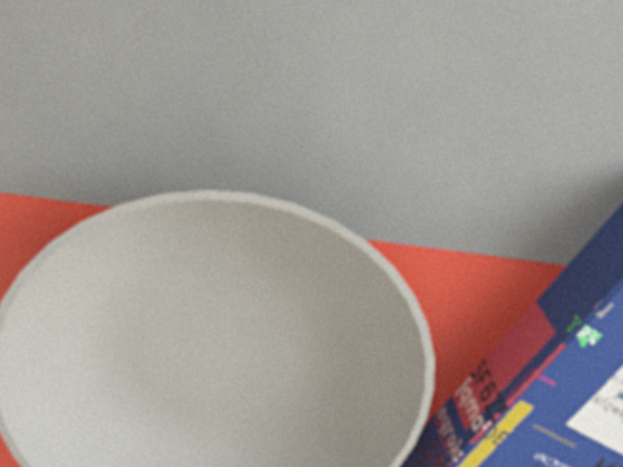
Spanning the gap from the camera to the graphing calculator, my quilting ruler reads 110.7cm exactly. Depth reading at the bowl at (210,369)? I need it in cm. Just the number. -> 28.8
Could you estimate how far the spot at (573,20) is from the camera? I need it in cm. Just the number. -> 24.3
